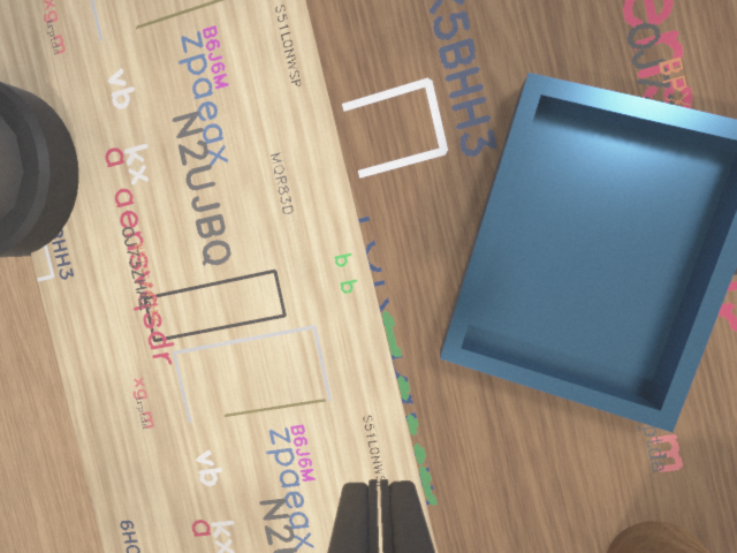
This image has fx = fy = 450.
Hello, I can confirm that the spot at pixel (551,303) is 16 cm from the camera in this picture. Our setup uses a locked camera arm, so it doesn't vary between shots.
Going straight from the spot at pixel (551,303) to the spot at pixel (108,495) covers 20.3 cm.
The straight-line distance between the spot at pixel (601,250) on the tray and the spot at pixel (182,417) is 17.6 cm.
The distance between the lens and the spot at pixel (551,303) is 16 cm.
